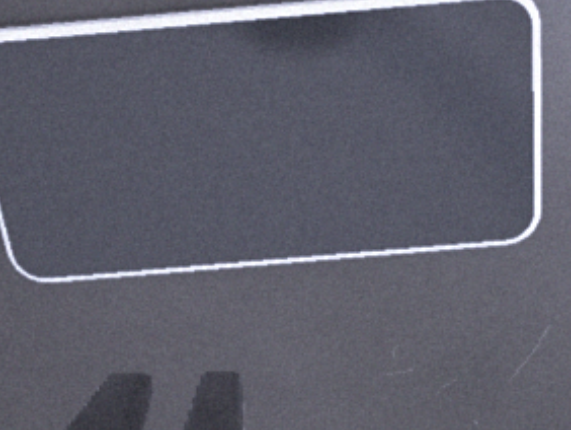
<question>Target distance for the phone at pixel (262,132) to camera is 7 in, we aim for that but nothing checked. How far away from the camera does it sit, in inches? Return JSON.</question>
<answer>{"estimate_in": 8.2}</answer>
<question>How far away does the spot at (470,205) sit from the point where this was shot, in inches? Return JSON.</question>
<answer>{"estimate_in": 8.4}</answer>
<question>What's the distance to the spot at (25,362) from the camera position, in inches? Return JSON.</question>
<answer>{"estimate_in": 10.1}</answer>
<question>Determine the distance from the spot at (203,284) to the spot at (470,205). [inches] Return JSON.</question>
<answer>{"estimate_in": 3.2}</answer>
